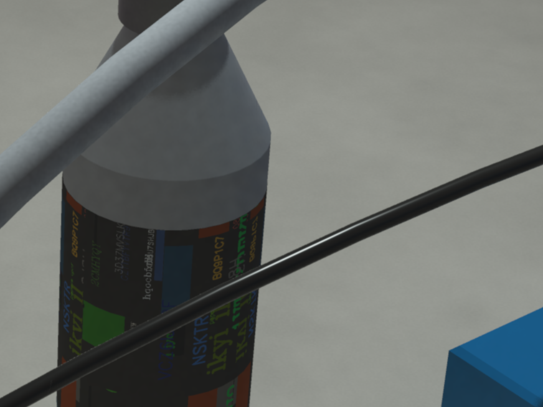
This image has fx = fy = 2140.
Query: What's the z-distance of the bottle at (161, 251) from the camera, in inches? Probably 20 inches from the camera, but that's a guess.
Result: Approximately 22.7 inches.
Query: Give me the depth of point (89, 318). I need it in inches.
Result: The camera is 23.5 inches from point (89, 318).
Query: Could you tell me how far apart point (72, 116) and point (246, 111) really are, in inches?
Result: Close to 9.8 inches.
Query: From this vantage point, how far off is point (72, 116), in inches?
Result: Roughly 13 inches.
